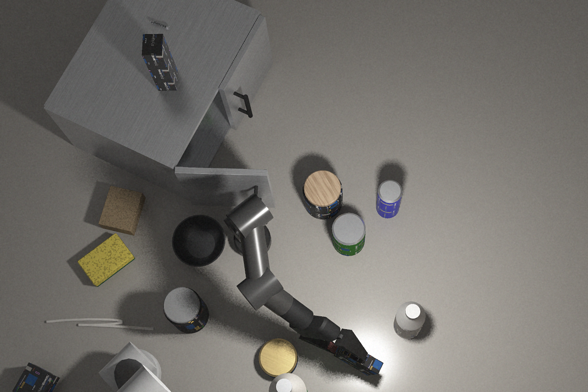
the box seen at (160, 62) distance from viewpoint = 1.88 m
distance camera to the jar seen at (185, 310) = 1.99 m
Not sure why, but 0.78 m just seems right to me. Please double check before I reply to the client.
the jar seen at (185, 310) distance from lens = 1.99 m
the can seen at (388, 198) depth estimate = 2.04 m
